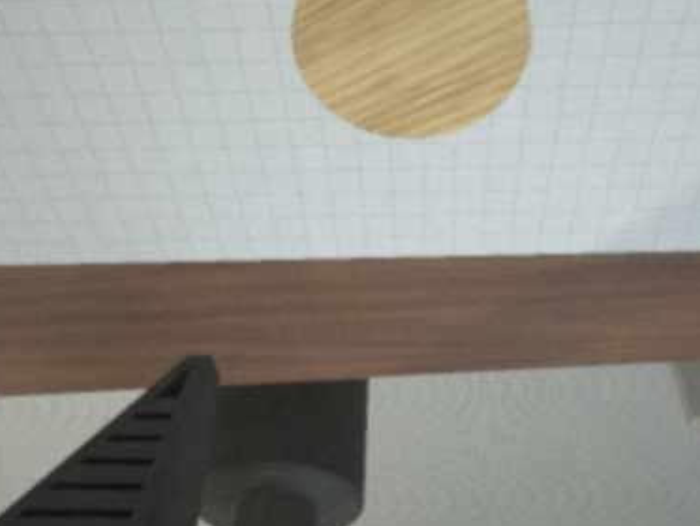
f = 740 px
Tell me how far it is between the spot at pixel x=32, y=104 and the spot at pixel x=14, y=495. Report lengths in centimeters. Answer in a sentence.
My estimate is 247.1 cm.
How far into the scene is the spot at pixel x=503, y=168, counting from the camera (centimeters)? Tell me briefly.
Estimated at 24.7 cm.
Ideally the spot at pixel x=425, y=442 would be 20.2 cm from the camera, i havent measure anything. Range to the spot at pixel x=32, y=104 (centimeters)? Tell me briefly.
Depth: 23.8 cm.
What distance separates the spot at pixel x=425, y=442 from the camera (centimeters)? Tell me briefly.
About 211.3 cm from the camera.
